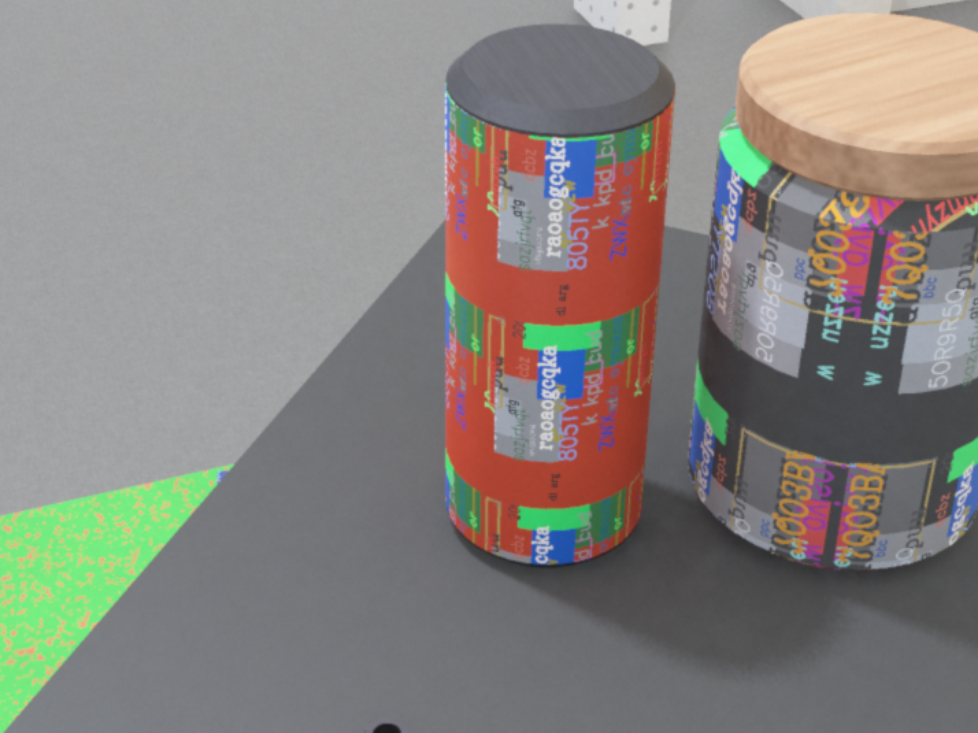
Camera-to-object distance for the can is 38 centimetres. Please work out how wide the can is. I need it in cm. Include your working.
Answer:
Depth ≈ 38.0 cm (as stated)
Opposite edges: (445, 295), (658, 295)
Size in pixels = 658 - 445 = 213 px
Focal length ≈ 1700 px
True size = depth · size in pixels / focal length = 38.0 · 213 / 1700 = 4.8 cm
